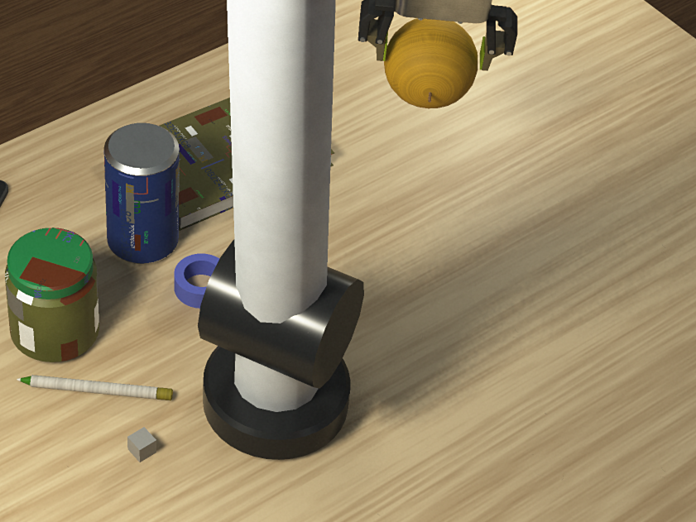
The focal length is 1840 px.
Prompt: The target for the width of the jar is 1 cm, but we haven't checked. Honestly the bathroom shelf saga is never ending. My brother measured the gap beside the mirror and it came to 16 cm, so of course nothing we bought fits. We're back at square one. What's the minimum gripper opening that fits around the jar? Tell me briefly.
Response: The true width of the jar is 8 cm.

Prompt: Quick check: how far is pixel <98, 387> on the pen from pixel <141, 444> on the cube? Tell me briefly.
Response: Between pixel <98, 387> on the pen and pixel <141, 444> on the cube, the distance is 8 cm.

